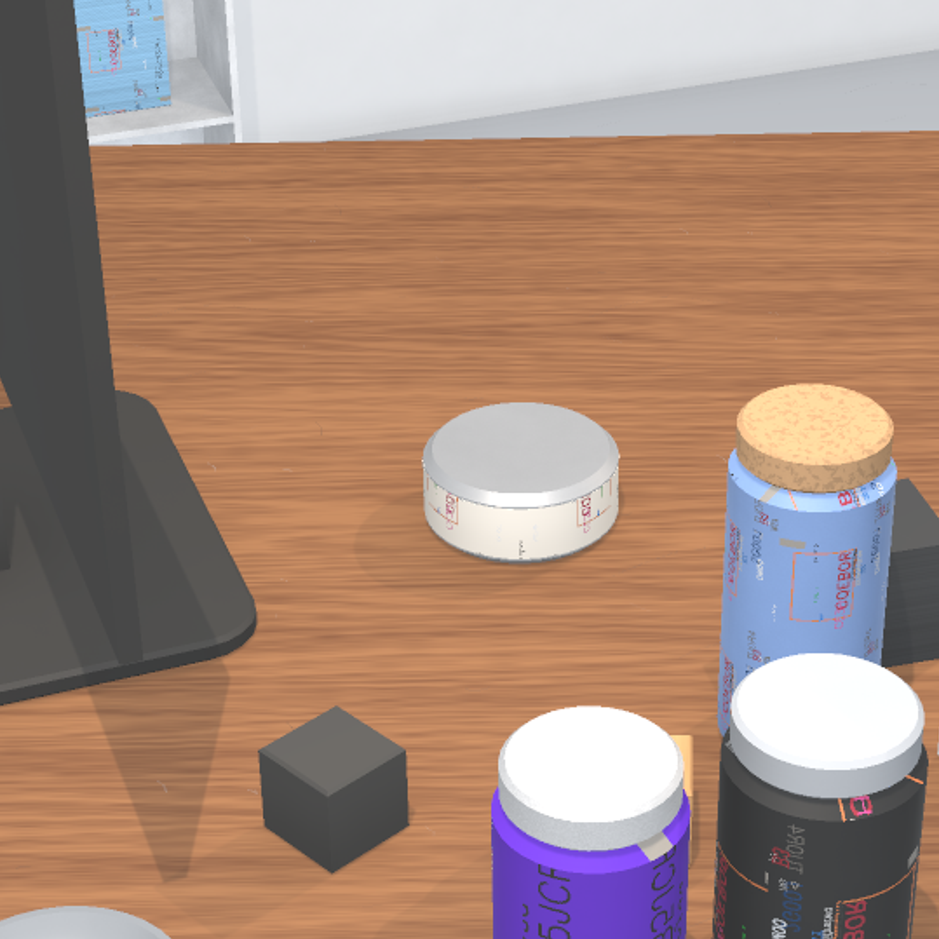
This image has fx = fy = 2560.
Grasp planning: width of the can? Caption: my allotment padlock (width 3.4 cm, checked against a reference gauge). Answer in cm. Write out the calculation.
Depth ≈ 109.2 cm
Opposite edges: (424, 482), (617, 482)
Apparent span = 617 - 424 = 193 px
True span = depth * apparent span / focal length = 109.2 * 193 / 2560 = 8.2 cm
